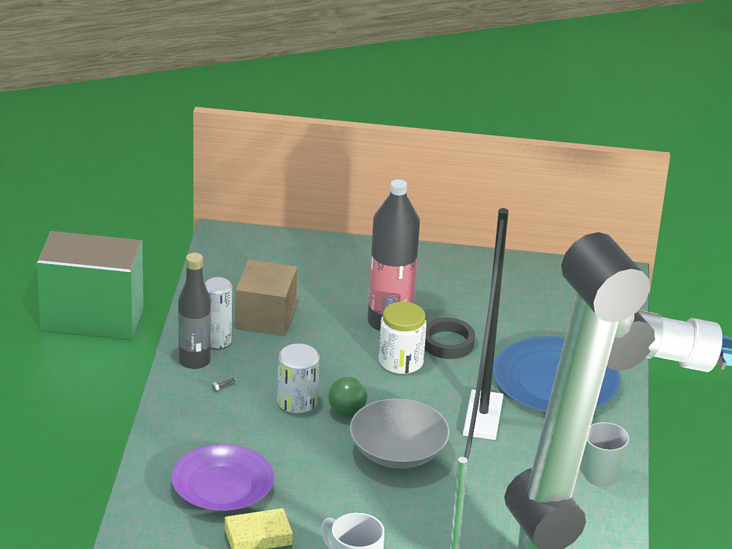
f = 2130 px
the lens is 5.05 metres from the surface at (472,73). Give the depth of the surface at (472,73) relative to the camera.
5.05 metres
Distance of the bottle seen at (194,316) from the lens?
About 3.15 metres
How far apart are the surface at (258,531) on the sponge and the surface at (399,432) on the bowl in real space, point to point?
About 0.32 metres
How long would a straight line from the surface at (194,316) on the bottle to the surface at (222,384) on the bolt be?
About 0.11 metres
